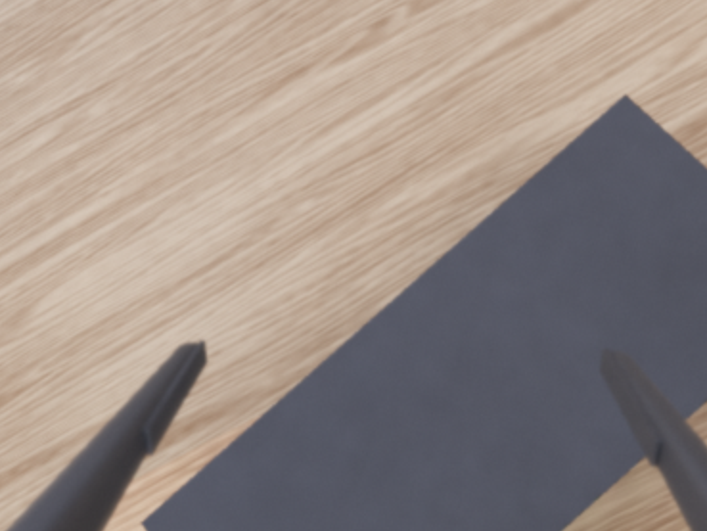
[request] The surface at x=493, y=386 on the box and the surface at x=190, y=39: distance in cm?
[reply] 25.2 centimeters
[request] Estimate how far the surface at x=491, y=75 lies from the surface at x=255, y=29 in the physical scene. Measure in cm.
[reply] 13 centimeters
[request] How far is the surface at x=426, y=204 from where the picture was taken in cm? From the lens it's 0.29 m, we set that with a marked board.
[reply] 29 centimeters
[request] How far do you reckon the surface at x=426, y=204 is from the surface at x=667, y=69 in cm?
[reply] 13 centimeters
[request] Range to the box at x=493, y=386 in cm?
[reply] 20.5 centimeters
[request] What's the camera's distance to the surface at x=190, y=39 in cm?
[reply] 33.5 centimeters
